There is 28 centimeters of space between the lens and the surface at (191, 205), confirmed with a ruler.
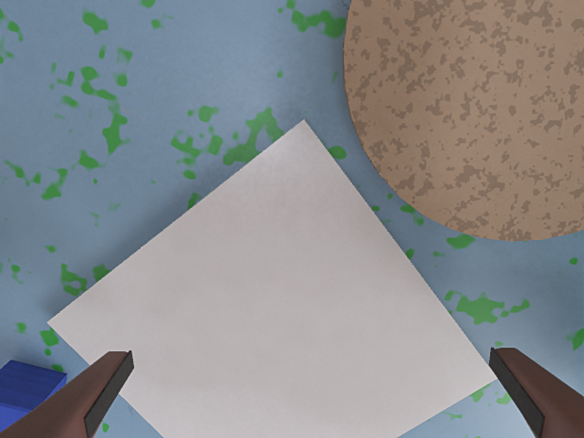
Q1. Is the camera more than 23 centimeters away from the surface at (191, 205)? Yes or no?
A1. Yes.

